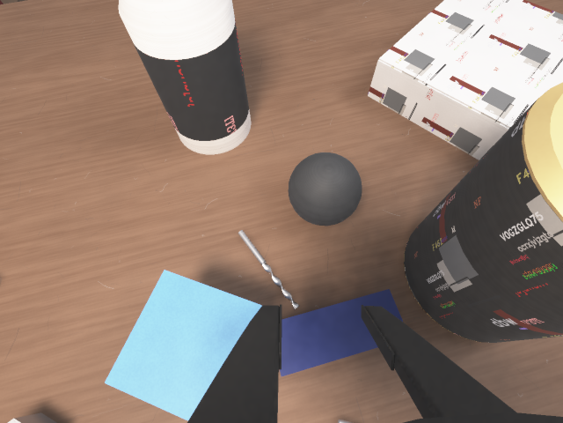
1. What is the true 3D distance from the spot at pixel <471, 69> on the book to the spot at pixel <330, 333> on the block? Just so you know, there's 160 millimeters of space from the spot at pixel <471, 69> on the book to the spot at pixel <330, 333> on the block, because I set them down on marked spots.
160 millimeters
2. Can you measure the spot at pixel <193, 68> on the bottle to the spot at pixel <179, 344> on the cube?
107 millimeters
